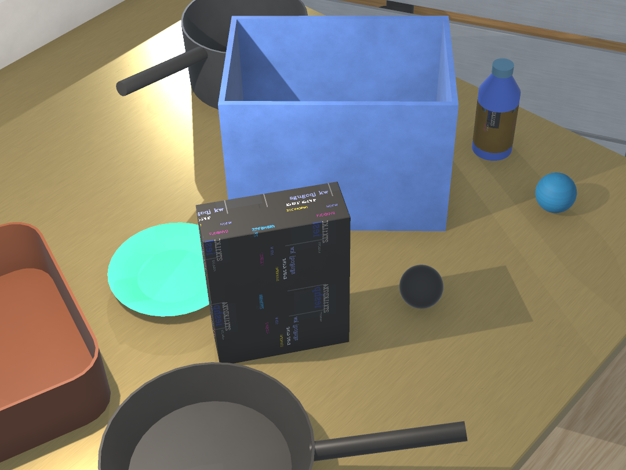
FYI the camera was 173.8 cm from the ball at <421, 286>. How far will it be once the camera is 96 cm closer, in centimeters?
77.8 cm
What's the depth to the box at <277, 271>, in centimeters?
157.9 cm
